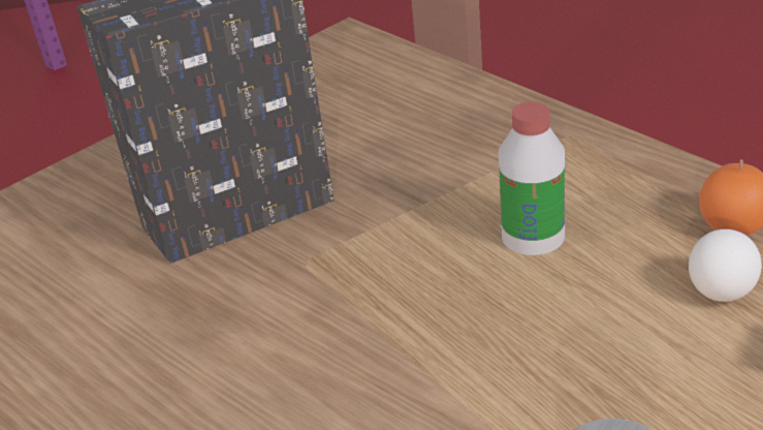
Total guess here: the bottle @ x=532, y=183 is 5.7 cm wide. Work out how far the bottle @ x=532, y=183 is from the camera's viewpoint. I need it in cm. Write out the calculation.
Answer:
Real span ≈ 5.1 cm
Edge pixels: (500, 178), (564, 178)
Span in the image = 564 − 500 = 64 px
Focal length ≈ 1150 px
Distance from the camera = focal length × real span / span in the image = 1150 × 5.1 / 64 = 91.6 cm
